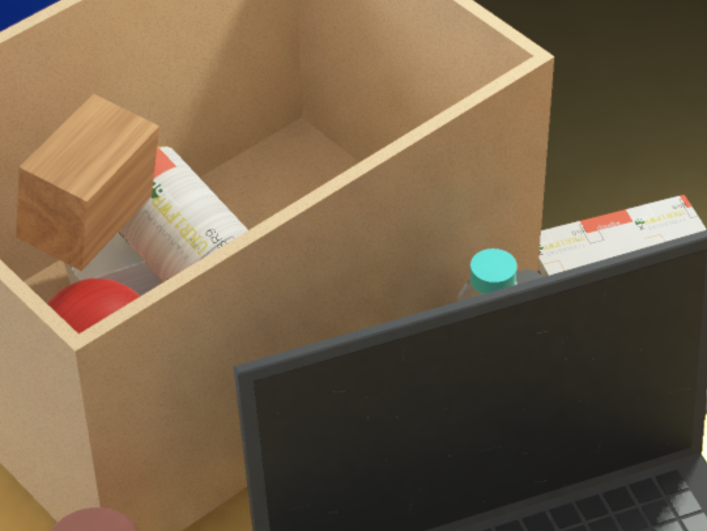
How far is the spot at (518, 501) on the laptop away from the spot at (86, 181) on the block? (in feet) Approx. 1.1 ft
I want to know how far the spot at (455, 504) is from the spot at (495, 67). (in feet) Approx. 1 ft
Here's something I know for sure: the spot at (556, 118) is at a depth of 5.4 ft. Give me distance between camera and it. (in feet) 5.4 ft
